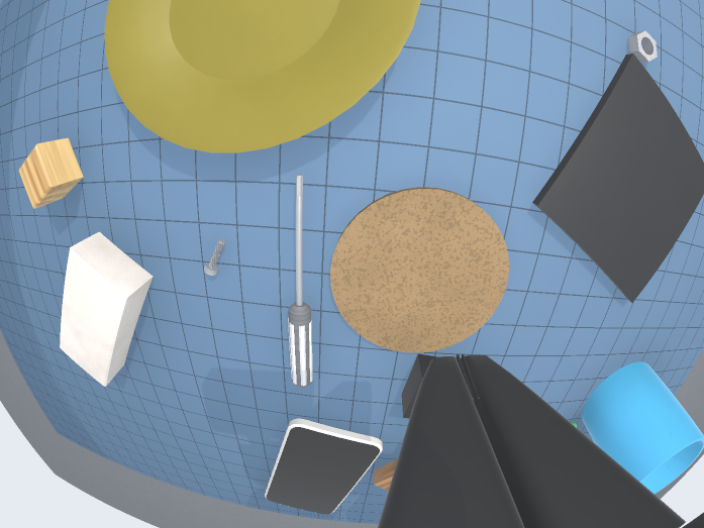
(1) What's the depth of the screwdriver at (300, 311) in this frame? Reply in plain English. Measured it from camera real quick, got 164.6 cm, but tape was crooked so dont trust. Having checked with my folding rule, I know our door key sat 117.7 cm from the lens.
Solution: Estimated at 17.3 cm.
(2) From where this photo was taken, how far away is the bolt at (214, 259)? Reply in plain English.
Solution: 17 cm or so.
